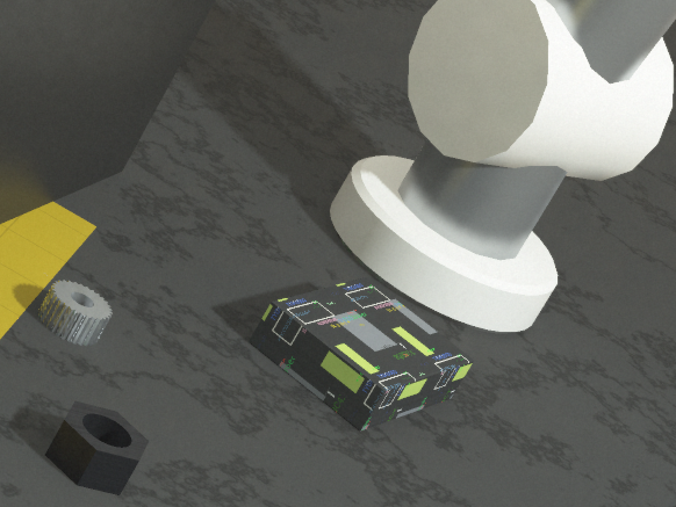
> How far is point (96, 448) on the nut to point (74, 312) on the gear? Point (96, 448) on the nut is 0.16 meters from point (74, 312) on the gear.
0.16 meters
